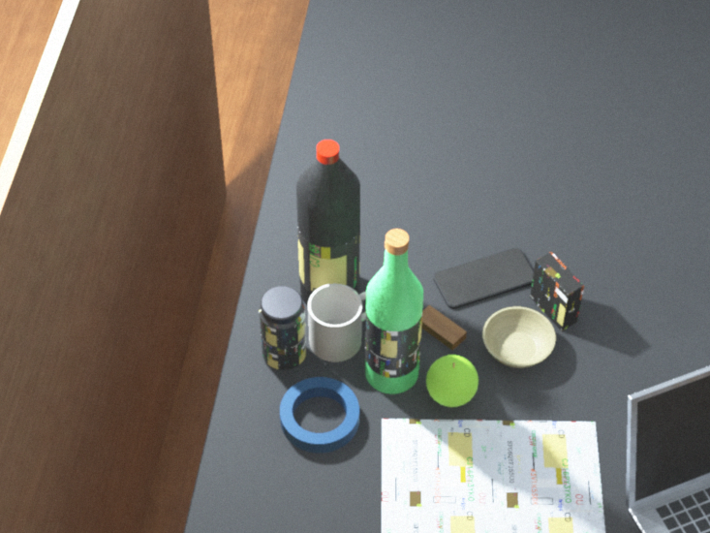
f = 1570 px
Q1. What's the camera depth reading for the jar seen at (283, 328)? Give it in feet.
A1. 7.1 feet

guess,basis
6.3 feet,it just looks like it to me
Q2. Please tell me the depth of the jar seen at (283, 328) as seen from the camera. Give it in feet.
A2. 7.1 feet

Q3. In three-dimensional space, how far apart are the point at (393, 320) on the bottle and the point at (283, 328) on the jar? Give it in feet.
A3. 0.6 feet

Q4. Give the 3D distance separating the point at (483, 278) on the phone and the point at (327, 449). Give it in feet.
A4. 1.2 feet

